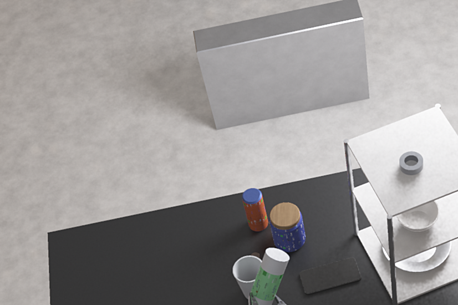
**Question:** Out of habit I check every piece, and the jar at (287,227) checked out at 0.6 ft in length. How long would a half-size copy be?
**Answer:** 0.3 ft

